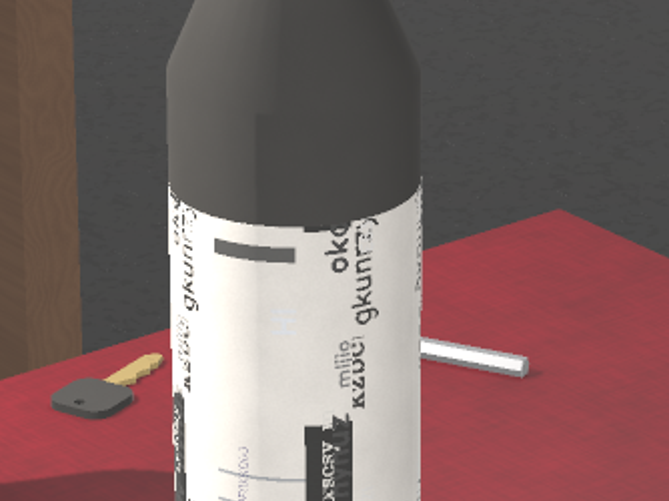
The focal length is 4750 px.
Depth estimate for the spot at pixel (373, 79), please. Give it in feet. Around 4.6 feet.
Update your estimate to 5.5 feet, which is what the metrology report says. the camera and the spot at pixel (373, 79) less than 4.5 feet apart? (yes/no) no
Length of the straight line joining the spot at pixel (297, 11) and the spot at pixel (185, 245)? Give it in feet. It comes to 0.3 feet.
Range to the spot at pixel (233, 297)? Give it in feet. It's 5.6 feet away.
